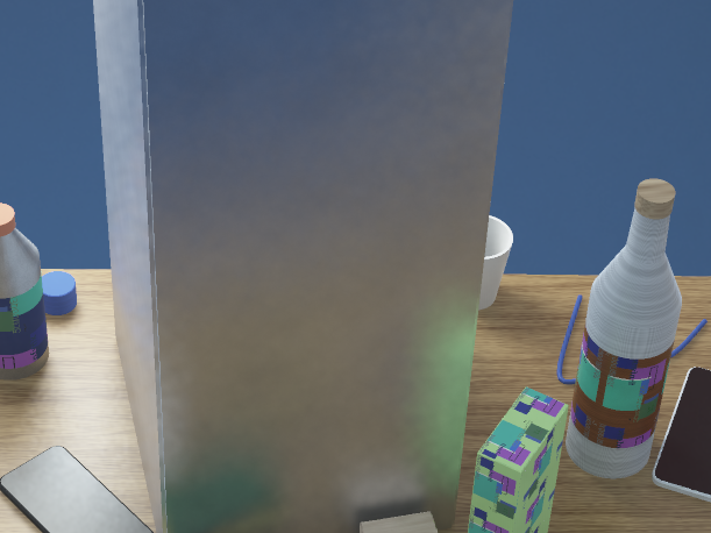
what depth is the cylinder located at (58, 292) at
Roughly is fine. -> 1.8 meters
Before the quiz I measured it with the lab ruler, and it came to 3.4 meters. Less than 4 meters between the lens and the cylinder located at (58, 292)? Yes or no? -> yes
